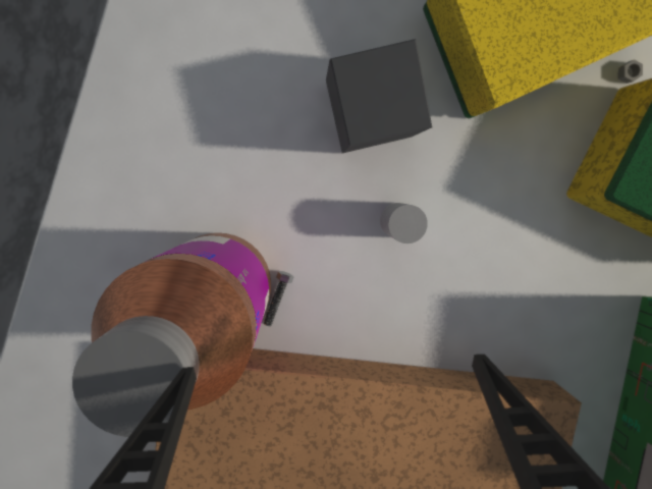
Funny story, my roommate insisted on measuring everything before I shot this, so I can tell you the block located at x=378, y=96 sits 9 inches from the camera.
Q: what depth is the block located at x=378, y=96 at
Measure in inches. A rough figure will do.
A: 9 inches
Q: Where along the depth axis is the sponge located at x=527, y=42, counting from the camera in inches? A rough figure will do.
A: roughly 9 inches
